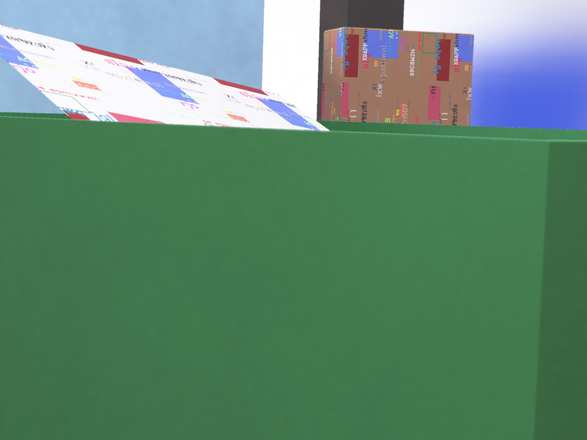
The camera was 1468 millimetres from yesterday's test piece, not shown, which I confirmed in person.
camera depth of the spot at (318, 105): 2508 millimetres.
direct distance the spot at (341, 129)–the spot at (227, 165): 379 millimetres.
